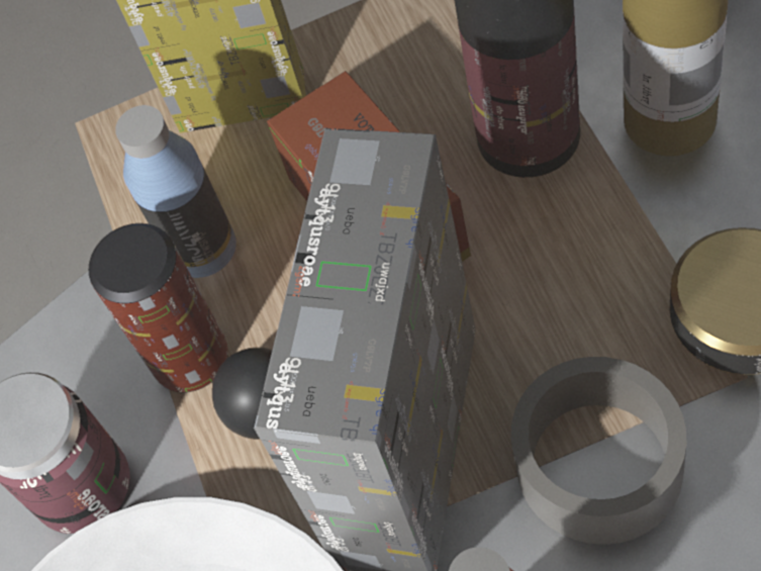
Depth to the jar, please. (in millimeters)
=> 785 mm
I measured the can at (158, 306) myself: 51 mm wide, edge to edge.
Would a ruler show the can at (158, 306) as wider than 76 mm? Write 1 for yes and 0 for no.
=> 0
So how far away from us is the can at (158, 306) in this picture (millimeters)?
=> 808 mm
